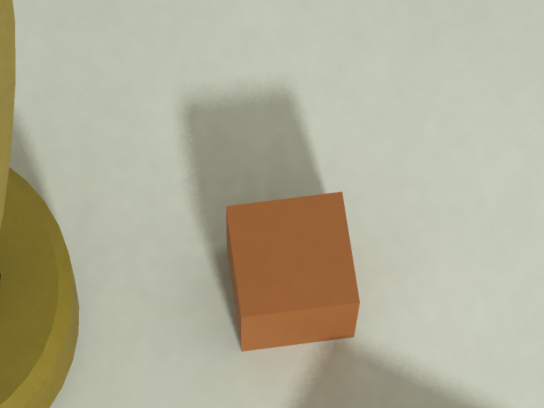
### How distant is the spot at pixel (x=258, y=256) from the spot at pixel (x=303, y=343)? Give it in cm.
4.2

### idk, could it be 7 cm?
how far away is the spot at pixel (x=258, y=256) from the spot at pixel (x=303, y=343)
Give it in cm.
4.2

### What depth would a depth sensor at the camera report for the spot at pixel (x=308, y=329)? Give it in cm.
65.9

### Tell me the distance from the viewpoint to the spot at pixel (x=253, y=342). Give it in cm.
66.4

